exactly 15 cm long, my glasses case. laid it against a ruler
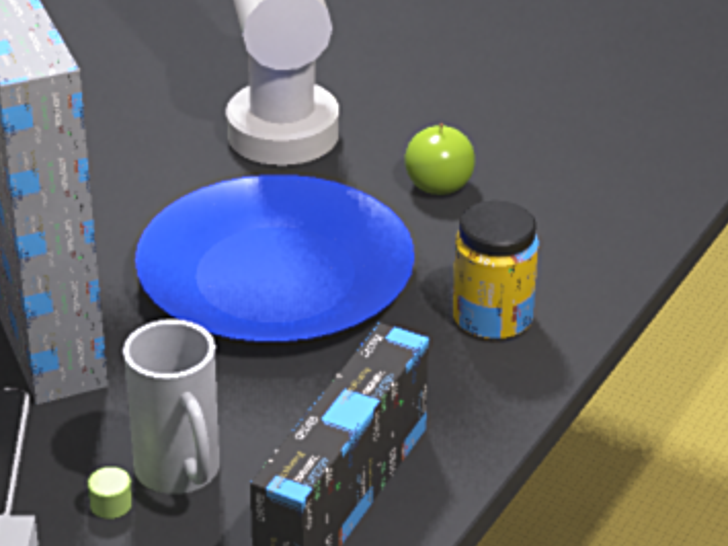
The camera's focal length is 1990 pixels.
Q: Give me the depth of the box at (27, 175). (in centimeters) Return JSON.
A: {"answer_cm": 144}
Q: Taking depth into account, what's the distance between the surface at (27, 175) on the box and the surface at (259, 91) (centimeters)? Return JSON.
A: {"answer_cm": 42}
